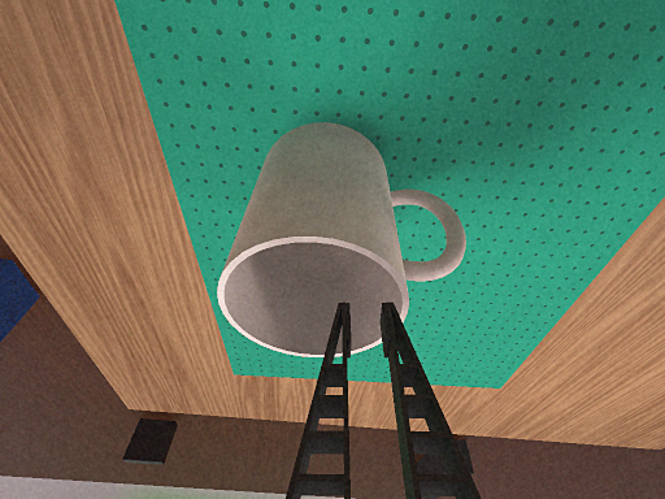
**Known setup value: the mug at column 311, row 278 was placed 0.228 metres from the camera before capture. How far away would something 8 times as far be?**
1.824 metres.

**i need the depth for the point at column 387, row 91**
~0.197 metres.

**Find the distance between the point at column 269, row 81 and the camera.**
~0.195 metres.

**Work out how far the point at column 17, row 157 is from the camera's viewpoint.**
~0.235 metres.

